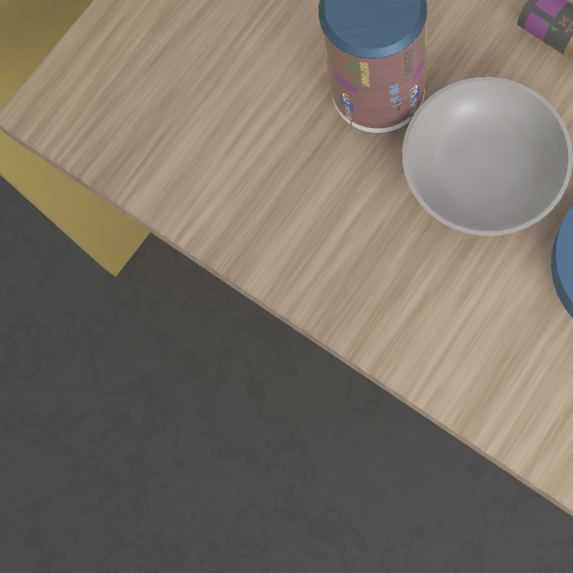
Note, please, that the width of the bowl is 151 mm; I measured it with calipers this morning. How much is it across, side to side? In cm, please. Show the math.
Real span ≈ 15.1 cm (your figure)
No estimate is needed, so the answer is 15.1 cm.
